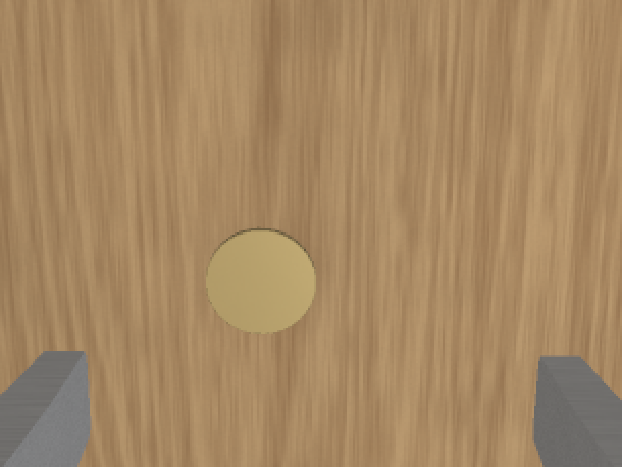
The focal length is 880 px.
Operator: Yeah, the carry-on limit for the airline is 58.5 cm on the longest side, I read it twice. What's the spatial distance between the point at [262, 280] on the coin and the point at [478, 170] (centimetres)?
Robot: Approximately 5.4 cm.
